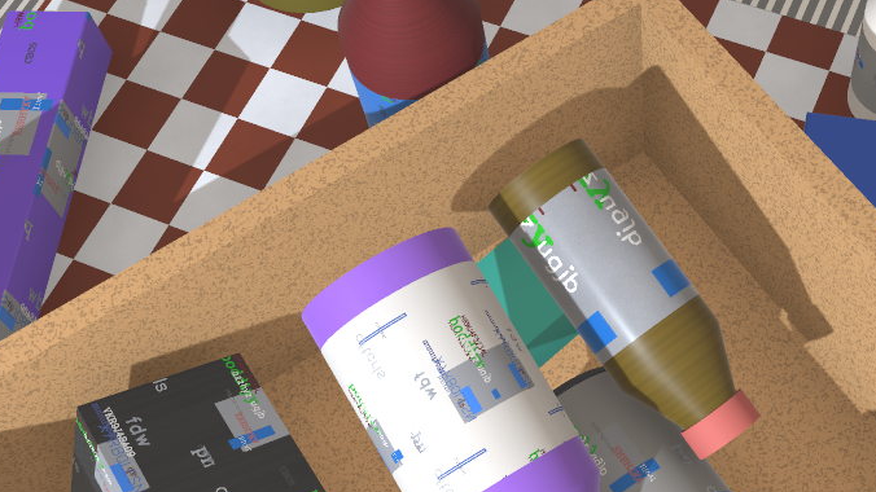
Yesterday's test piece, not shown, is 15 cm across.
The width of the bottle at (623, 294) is 4.6 cm.
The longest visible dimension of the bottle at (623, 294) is 13.1 cm.
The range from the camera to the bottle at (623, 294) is 50.9 cm.
